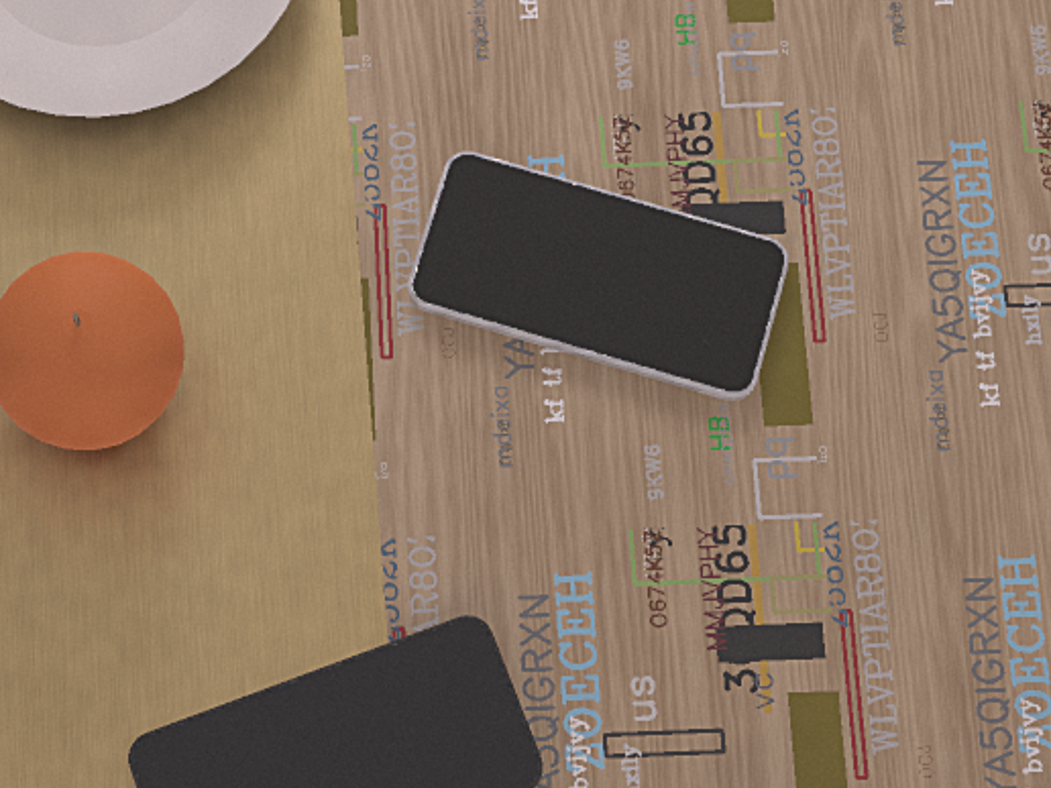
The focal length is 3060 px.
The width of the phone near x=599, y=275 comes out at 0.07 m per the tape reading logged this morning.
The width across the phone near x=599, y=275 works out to 0.07 m.
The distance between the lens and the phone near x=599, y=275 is 1.23 m.
